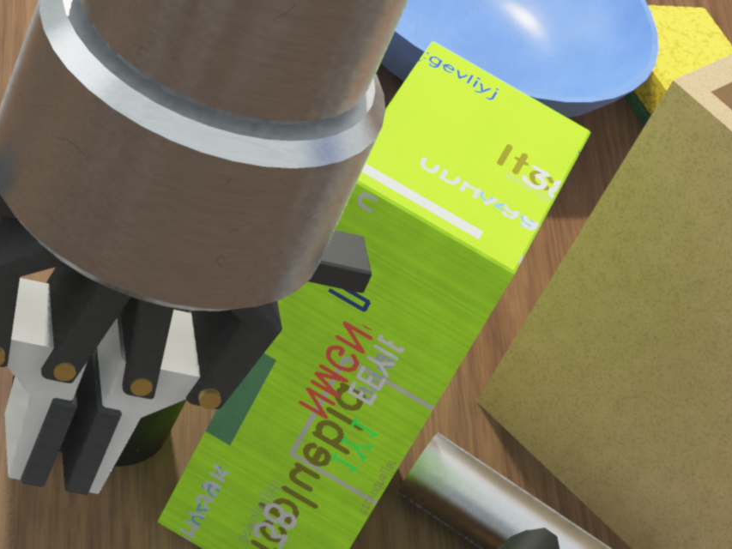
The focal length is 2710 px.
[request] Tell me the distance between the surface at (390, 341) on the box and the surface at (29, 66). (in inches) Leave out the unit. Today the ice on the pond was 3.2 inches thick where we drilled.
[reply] 14.7
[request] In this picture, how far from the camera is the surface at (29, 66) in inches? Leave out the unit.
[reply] 20.3
